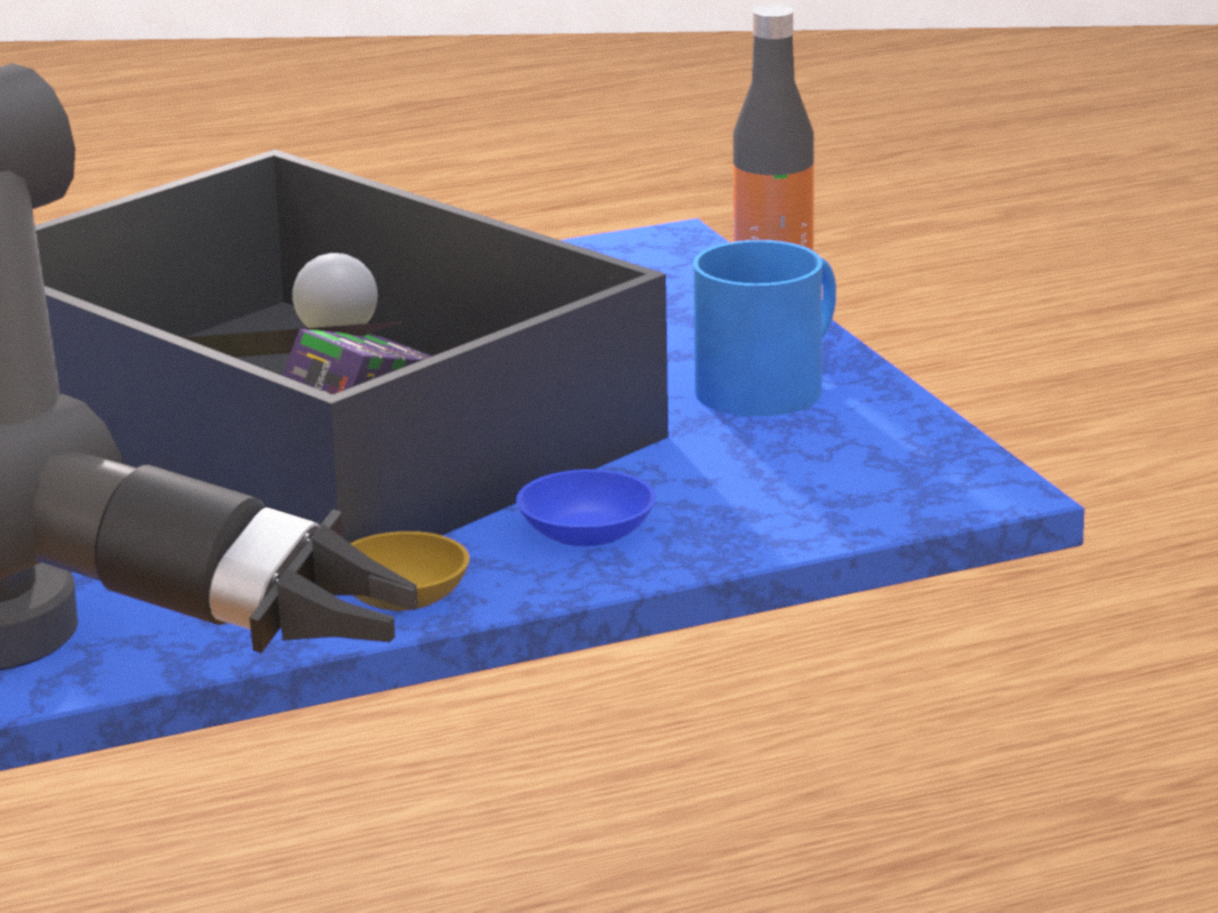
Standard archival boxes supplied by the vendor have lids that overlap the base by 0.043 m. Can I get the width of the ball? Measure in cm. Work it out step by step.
Depth ≈ 228.3 cm
Edges: (292, 292), (375, 286)
Size in pixels = √((375 - 292)² + (292 - 286)²) = 83 px
Focal length ≈ 3390 px
Actual size = depth · size in pixels / focal length = 228.3 · 83 / 3390 = 5.6 cm
